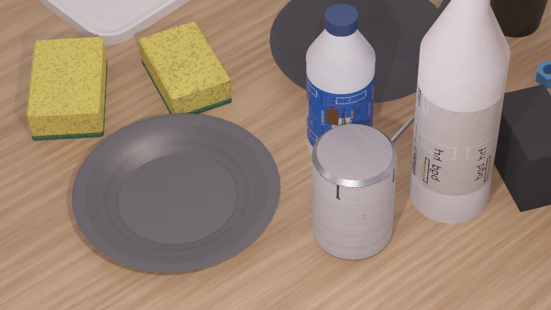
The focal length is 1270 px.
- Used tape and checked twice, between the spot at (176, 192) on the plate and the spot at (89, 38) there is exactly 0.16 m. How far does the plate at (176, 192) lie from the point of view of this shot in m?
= 0.932
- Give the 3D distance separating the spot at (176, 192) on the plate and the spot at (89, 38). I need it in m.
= 0.16
